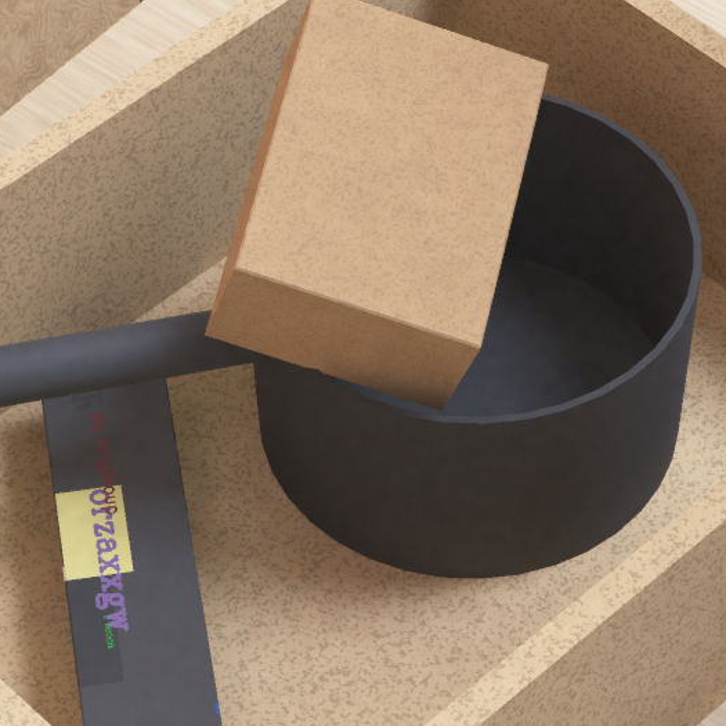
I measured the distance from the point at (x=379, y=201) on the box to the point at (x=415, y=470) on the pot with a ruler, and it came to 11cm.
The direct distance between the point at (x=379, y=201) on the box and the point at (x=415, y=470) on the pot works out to 11cm.
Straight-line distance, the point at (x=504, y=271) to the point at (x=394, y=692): 22cm.
